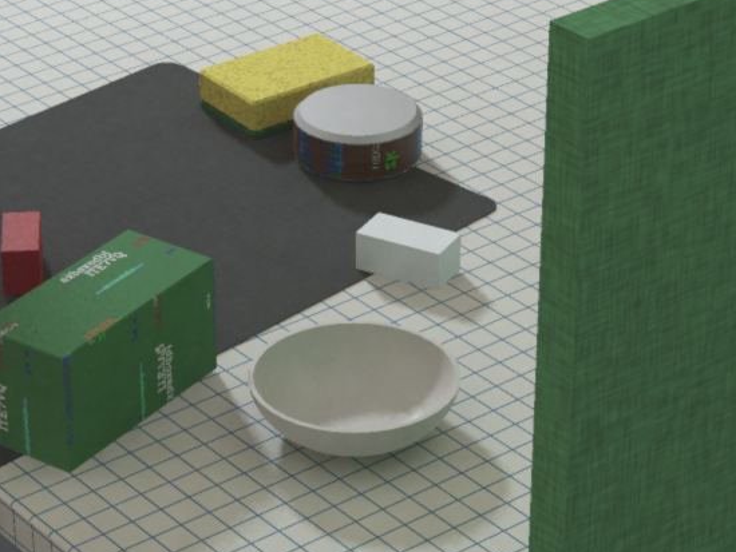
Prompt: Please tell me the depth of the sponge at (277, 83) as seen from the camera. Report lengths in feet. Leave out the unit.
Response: 6.1

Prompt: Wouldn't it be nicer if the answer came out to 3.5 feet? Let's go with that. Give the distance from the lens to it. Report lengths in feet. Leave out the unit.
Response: 6.1

